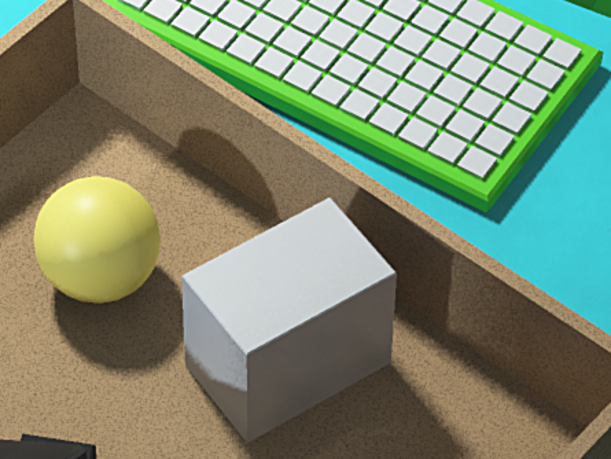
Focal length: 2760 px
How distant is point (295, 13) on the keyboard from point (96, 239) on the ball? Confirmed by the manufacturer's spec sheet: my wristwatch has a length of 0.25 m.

Roughly 0.23 m.

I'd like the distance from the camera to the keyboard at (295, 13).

Roughly 1.59 m.

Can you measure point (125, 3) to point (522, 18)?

Roughly 0.23 m.

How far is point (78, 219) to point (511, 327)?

Roughly 0.23 m.

